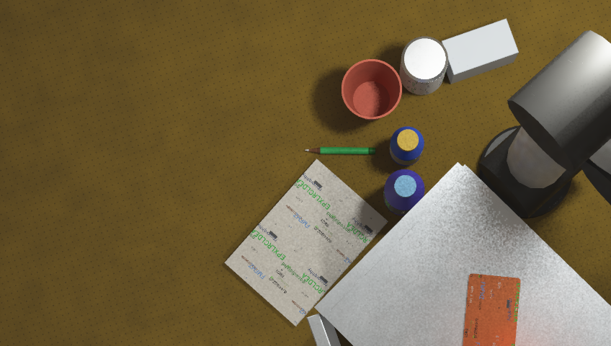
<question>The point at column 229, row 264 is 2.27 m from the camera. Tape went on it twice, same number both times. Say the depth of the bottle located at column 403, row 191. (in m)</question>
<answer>about 2.12 m</answer>
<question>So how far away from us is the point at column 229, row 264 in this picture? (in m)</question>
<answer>2.27 m</answer>
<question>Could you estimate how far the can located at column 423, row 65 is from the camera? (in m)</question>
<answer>about 2.18 m</answer>
